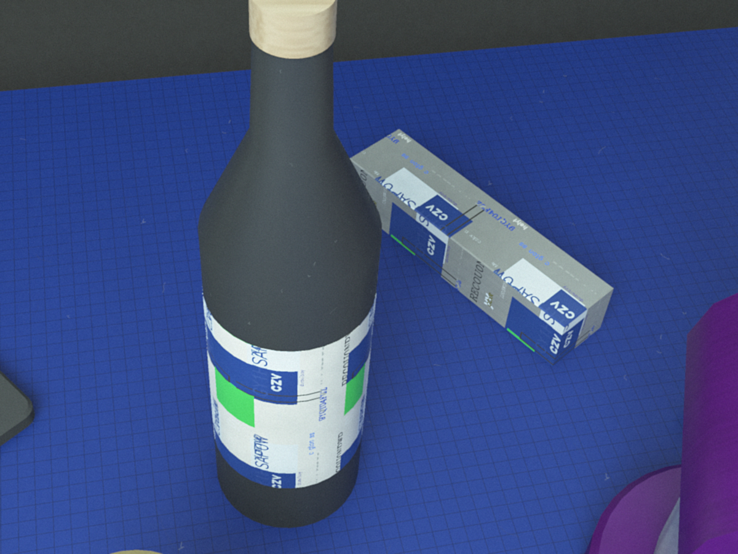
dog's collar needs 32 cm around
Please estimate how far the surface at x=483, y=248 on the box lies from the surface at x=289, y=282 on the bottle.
Just about 24.9 cm.
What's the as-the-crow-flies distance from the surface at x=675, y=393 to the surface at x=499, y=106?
Looks like 26 cm.
